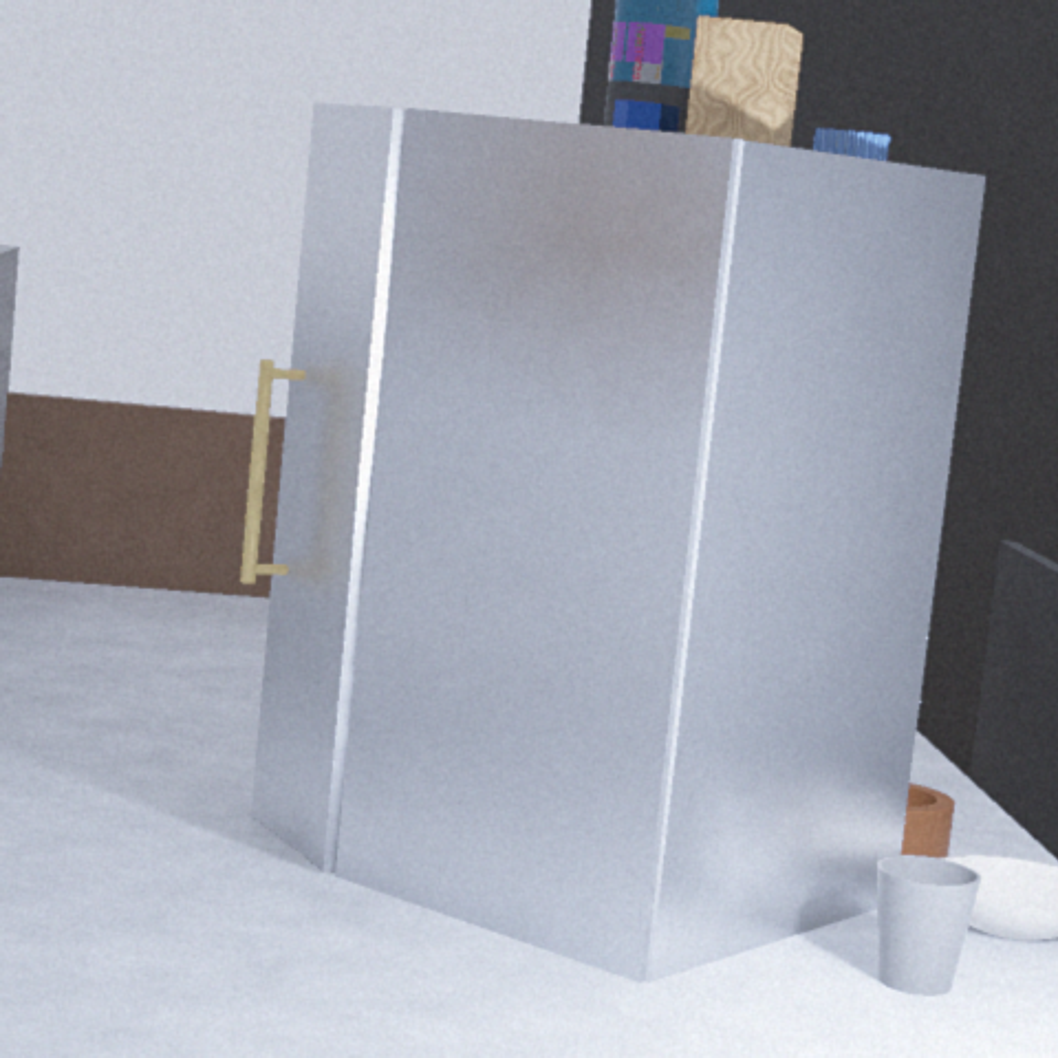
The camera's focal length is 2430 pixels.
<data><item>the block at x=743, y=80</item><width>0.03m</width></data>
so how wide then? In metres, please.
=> 0.03m
